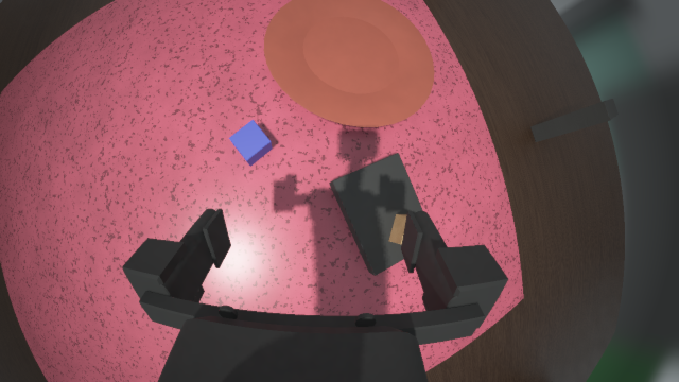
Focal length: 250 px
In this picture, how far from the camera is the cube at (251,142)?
The depth of the cube at (251,142) is 22.6 centimeters.

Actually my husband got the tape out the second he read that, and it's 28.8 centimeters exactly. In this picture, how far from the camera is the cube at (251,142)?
Measured from the camera, the cube at (251,142) is 28.8 centimeters away.

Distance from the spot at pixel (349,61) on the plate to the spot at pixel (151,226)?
Between the spot at pixel (349,61) on the plate and the spot at pixel (151,226), the distance is 39.7 centimeters.

